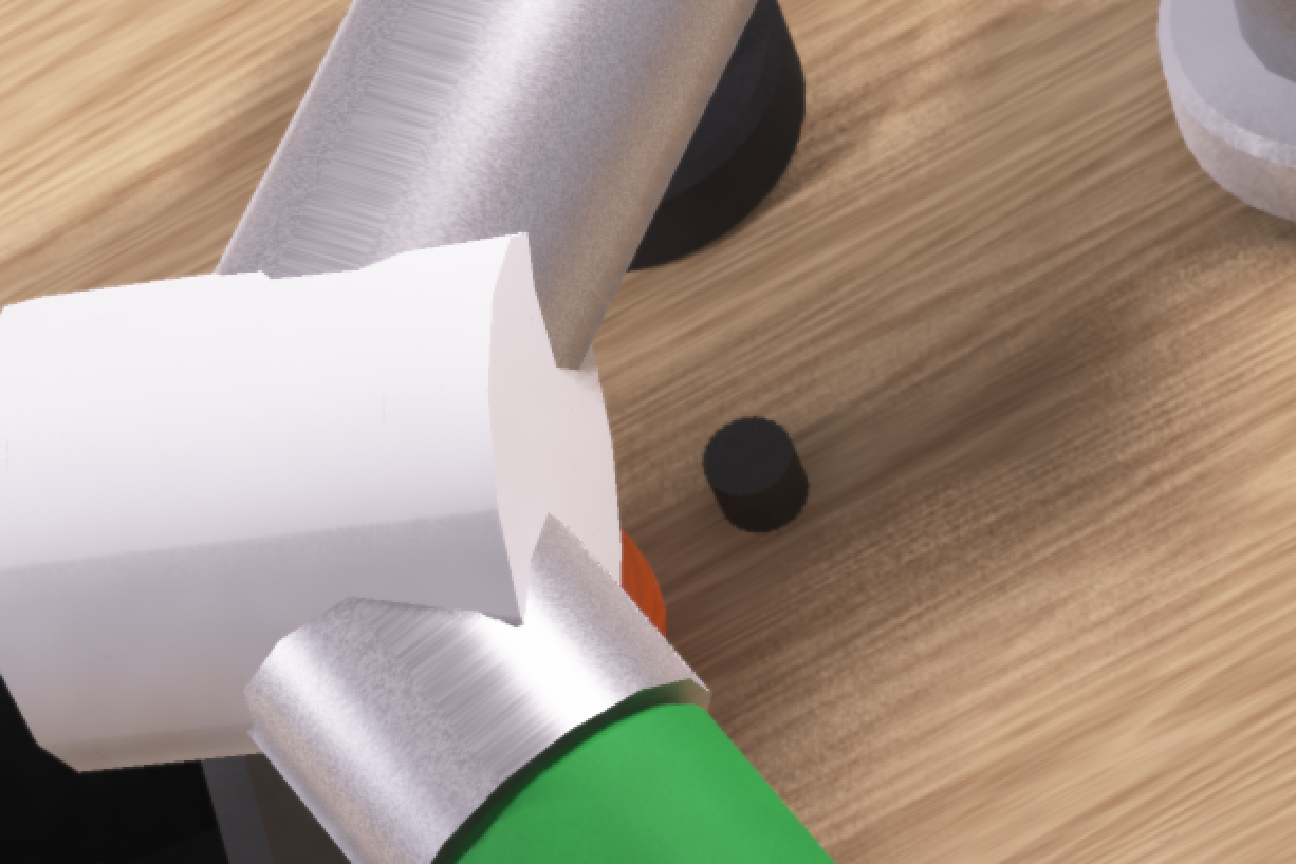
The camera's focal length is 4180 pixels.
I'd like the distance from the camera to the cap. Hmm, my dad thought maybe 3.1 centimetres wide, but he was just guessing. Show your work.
True span ≈ 2.4 cm
Endpoints: (714, 495), (796, 455)
Apparent span = sqrt((796 - 714)^2 + (495 - 455)^2) = 91 px
Distance = focal length * true span / apparent span = 4180 * 2.4 / 91 = 110.2 cm
